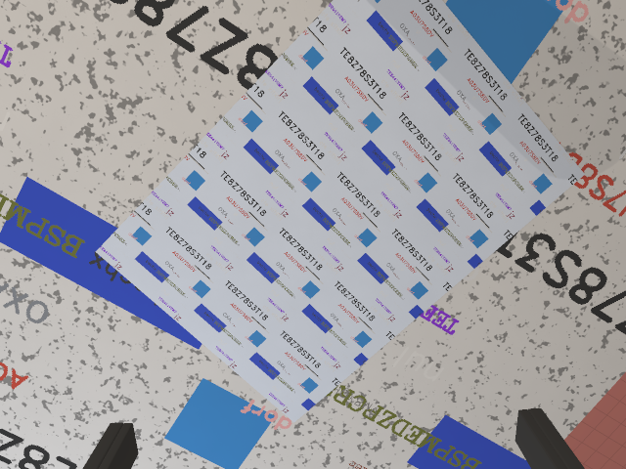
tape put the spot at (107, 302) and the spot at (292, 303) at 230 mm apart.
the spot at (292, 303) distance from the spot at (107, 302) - 230 mm
